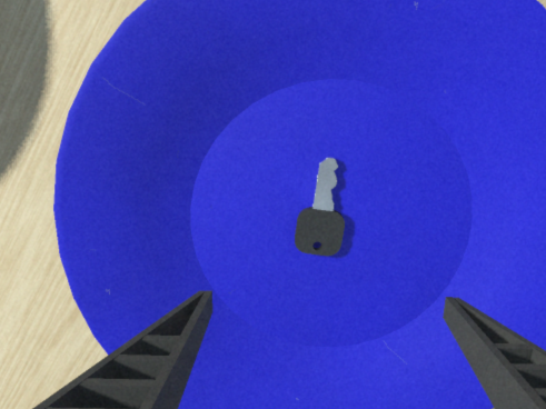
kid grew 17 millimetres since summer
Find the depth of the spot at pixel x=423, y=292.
approx. 187 millimetres
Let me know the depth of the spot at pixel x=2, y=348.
approx. 209 millimetres
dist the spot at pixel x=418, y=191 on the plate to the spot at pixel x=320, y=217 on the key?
approx. 42 millimetres
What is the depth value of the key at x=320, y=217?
approx. 176 millimetres
